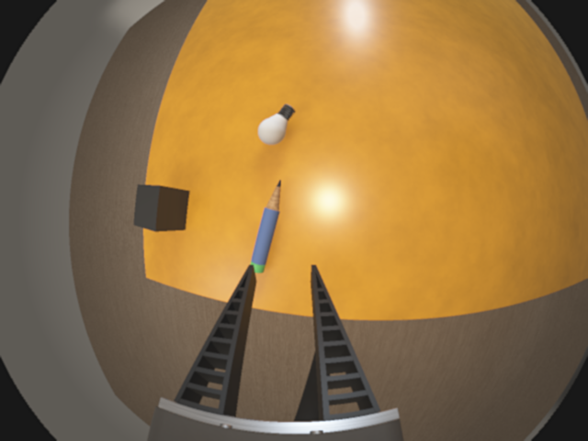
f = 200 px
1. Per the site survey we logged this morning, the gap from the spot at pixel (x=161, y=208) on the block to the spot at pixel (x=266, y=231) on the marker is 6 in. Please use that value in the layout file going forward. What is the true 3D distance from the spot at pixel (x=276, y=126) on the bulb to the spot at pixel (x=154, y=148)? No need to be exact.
Roughly 11 in
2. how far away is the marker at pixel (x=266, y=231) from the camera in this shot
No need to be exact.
Roughly 9 in
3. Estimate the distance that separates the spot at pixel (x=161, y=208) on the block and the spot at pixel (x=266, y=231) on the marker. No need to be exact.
6 in
